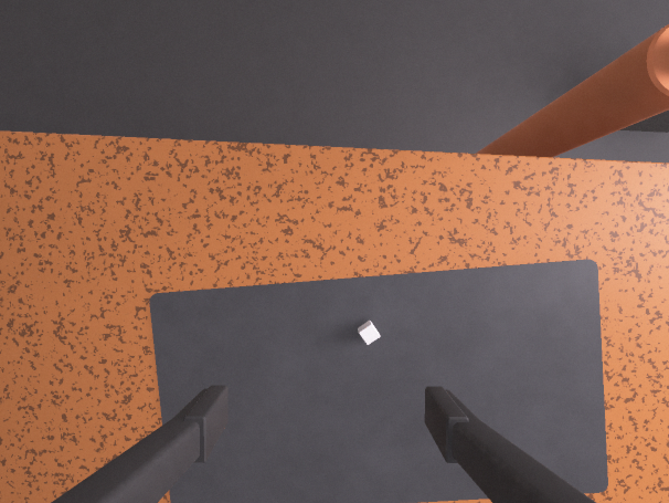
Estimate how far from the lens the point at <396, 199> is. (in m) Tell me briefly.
0.357 metres or so.

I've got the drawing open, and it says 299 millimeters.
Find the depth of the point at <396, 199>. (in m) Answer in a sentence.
The camera is 0.299 metres from the point at <396, 199>.

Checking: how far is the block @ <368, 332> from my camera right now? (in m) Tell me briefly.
0.285 metres.

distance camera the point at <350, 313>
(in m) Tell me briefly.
Depth: 0.301 metres.

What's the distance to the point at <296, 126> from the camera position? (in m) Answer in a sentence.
The camera is 1.067 metres from the point at <296, 126>.

